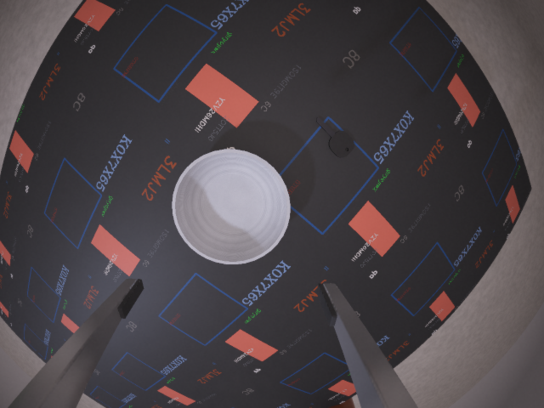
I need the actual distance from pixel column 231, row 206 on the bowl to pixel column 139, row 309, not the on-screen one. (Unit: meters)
0.2 metres
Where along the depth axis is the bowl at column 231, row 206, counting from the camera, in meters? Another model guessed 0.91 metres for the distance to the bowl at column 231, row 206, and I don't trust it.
0.24 metres
